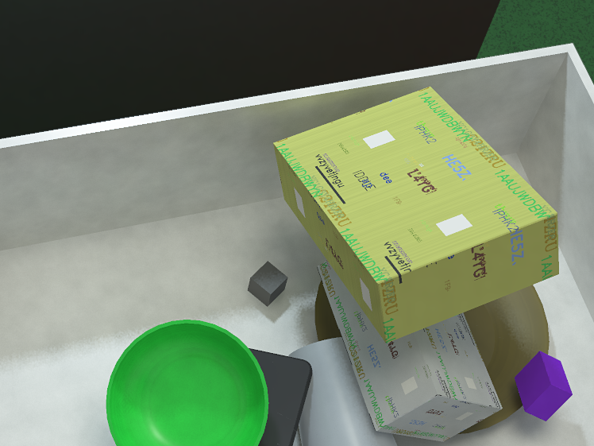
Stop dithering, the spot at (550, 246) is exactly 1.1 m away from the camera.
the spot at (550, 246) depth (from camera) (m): 1.1
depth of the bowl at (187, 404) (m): 1.159
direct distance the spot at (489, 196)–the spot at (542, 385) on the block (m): 0.229
